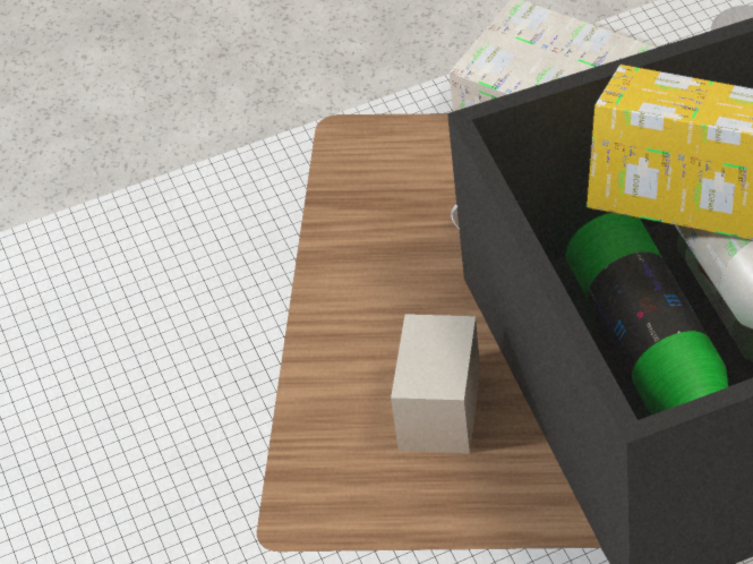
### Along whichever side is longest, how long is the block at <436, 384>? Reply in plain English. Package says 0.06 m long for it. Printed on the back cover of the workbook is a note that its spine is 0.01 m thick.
Along its longest axis, the block at <436, 384> measures 0.06 m.

